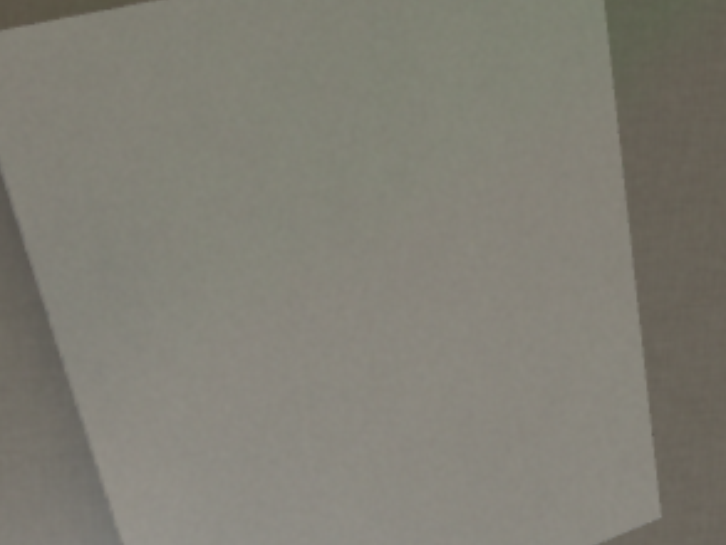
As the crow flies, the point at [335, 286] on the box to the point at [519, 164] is 3 inches.
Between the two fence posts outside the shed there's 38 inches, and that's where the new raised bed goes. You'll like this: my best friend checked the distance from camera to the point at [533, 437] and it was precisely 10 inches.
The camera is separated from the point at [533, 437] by 10 inches.
